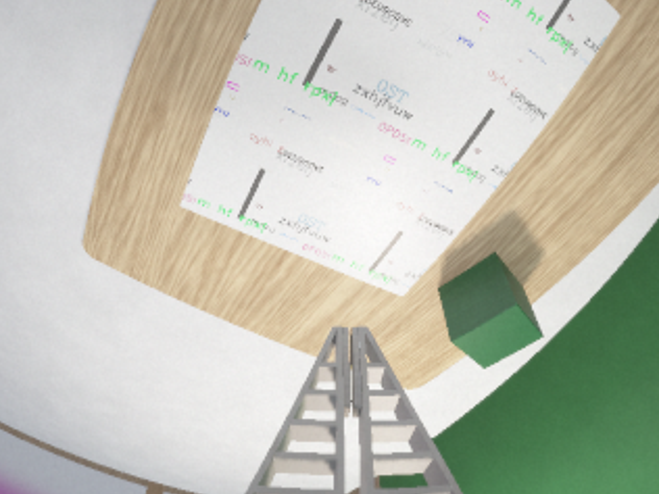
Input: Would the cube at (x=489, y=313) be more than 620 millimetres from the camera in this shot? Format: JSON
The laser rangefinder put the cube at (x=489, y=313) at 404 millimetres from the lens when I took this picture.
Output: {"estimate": false}
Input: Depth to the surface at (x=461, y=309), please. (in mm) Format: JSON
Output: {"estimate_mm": 437}
